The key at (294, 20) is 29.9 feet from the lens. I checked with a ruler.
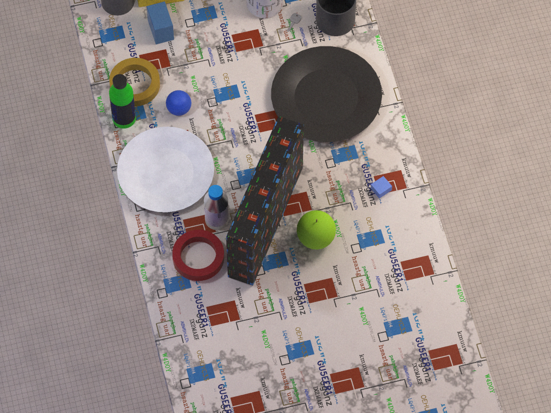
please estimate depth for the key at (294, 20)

29.9 feet

